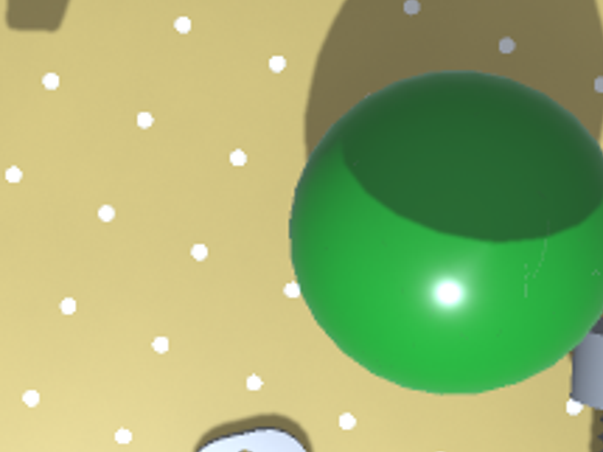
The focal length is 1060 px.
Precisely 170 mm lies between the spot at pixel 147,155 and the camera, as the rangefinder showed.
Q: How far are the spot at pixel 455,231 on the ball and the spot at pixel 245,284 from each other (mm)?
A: Approximately 51 mm.
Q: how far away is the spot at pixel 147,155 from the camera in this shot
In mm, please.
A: 170 mm.
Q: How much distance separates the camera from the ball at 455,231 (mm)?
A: Approximately 129 mm.
